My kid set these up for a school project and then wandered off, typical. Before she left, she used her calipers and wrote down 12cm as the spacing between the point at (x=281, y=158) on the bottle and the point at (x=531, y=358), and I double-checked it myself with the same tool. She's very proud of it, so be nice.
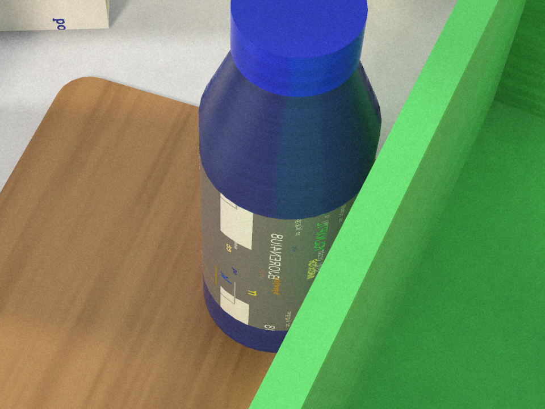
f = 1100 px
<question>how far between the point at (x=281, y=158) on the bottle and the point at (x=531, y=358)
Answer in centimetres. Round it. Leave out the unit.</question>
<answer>12</answer>
